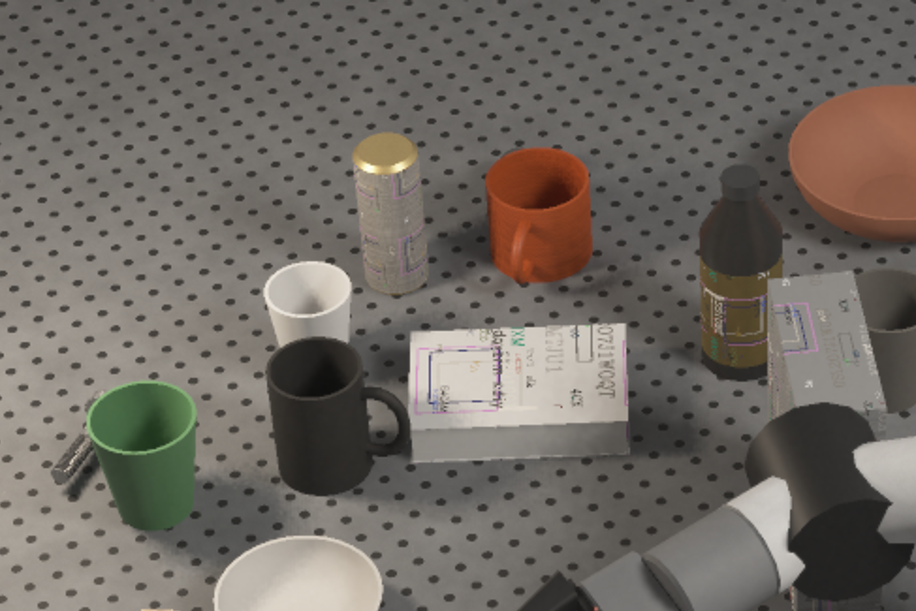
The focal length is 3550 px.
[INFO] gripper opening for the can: 0.05 metres
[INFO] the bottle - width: 0.06 metres
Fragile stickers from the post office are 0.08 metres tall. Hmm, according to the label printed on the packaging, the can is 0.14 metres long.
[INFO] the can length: 0.14 metres
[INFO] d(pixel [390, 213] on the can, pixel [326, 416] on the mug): 0.24 metres
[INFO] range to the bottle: 2.78 metres
